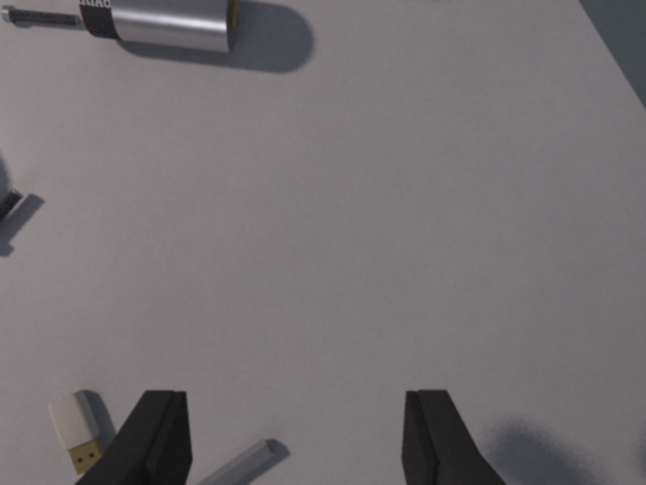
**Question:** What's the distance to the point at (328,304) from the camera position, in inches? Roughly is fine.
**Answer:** ~10in

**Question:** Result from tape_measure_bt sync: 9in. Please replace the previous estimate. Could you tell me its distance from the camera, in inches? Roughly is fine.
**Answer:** 9in

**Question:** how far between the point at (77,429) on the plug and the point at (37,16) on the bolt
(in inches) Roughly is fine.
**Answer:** ~7in

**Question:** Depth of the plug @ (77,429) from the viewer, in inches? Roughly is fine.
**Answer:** ~8in

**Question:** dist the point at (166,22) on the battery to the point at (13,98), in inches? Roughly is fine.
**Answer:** ~3in

